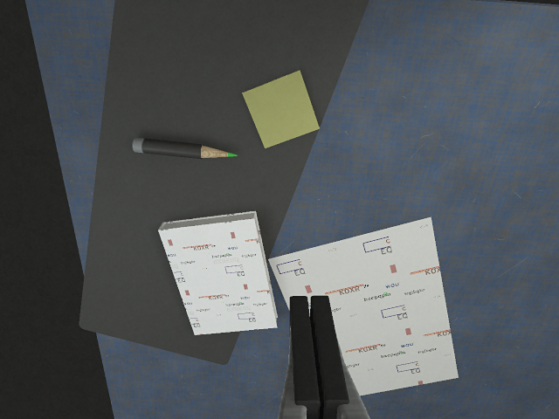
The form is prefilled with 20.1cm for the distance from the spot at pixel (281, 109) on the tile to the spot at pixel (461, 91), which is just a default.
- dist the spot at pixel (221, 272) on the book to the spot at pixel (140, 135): 19.2cm
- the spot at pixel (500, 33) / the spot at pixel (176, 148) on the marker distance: 34.5cm
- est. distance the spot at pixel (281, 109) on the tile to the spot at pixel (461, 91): 18.7cm
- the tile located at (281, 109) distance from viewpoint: 39.4cm
